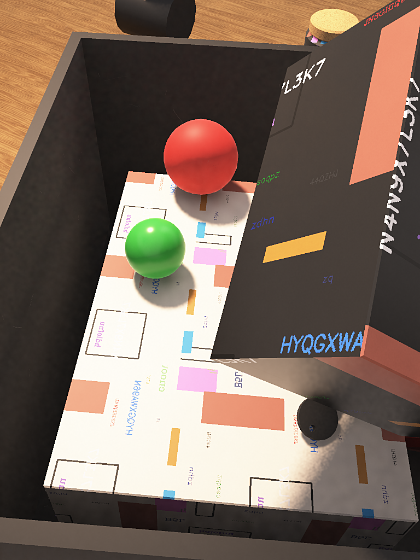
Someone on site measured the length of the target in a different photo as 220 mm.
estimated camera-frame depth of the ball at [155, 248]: 381 mm
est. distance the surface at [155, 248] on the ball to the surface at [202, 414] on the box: 114 mm
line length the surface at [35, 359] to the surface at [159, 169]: 246 mm
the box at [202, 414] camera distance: 341 mm
